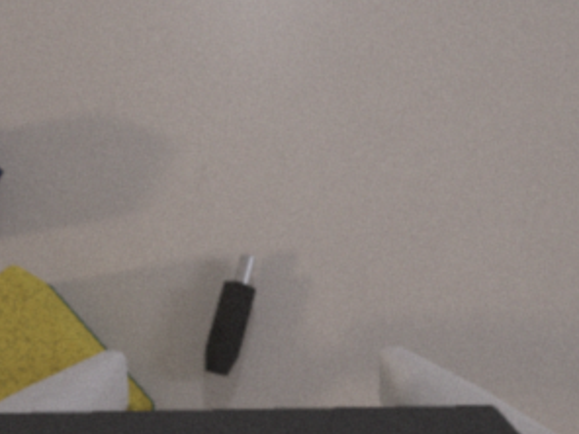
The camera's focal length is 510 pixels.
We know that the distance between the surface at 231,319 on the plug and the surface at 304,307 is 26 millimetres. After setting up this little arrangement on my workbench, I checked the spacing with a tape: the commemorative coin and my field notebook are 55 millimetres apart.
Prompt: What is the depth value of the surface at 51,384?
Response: The depth is 100 millimetres.

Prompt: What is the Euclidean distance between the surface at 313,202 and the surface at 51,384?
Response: 103 millimetres

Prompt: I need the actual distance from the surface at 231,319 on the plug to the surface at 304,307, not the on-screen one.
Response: From what you told me, 26 millimetres.

